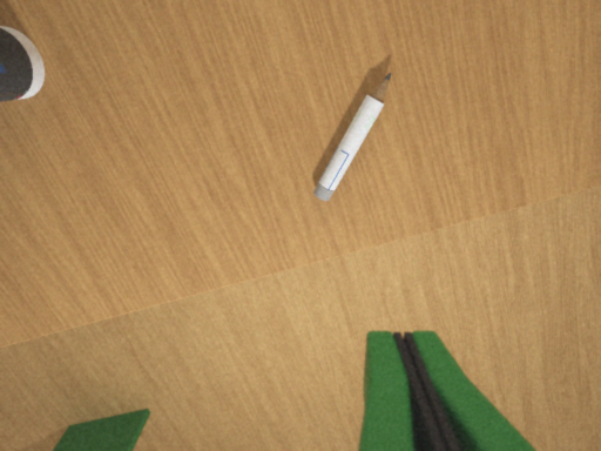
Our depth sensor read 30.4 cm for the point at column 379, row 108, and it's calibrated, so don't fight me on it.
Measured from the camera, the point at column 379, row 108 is 30.4 cm away.
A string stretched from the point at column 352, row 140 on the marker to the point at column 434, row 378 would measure 25.8 cm.
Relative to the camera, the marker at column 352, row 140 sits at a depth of 31.3 cm.
